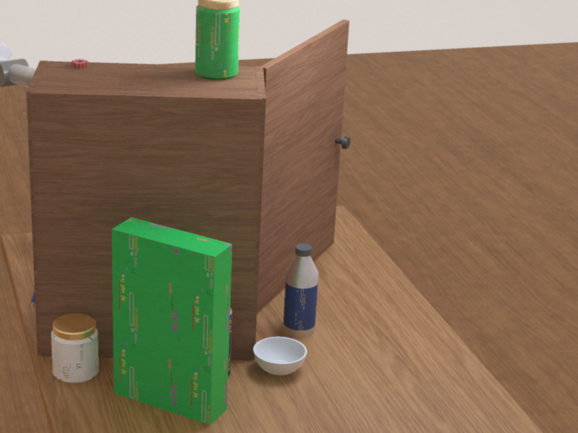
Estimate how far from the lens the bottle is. 2.35 metres.
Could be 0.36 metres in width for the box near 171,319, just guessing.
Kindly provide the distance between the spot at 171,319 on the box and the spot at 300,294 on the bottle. 0.36 metres.
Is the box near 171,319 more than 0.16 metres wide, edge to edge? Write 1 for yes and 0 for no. 1
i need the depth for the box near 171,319 2.06 metres.
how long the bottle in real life 0.18 metres.
